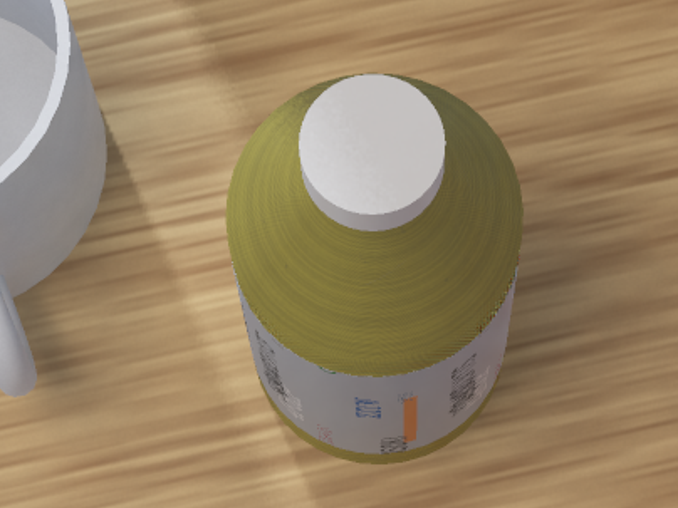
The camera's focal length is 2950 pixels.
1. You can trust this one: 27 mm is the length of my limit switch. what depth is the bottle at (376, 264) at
around 627 mm
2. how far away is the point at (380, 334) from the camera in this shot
around 642 mm
